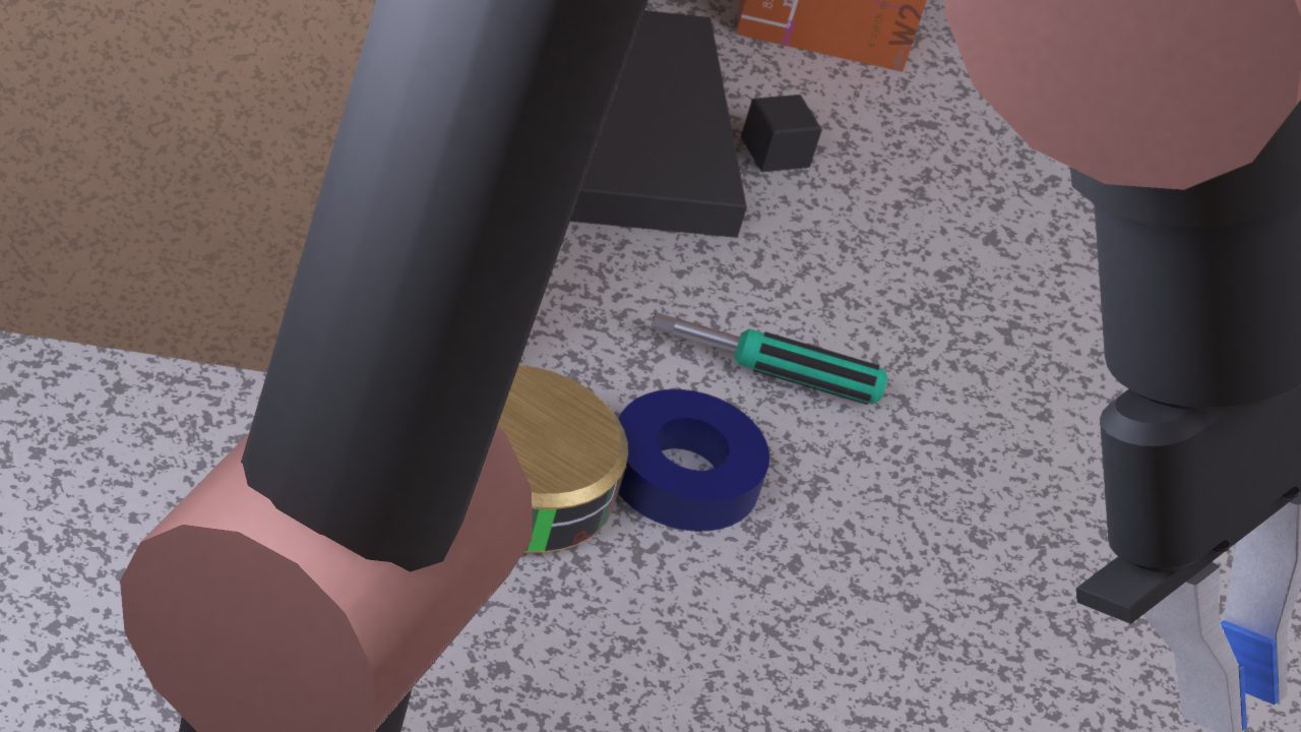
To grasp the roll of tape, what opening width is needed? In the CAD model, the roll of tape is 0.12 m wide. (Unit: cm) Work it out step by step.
True size ~ 12.0 cm (your figure)
There's nothing to calculate: the width is 12.0 cm.
